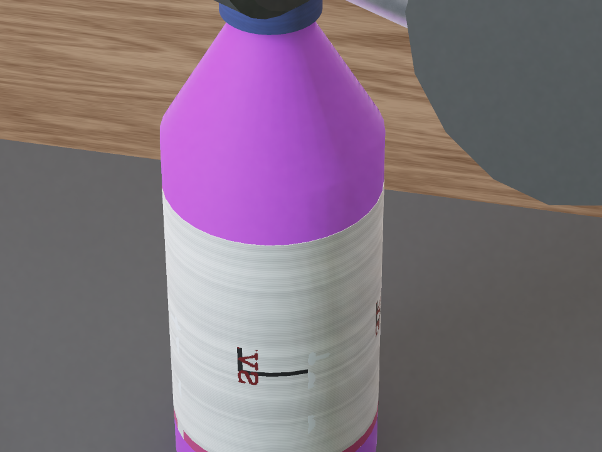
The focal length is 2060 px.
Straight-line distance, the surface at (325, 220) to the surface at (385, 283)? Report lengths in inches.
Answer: 6.5
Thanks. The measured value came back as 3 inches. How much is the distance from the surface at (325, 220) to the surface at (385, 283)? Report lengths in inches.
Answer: 3
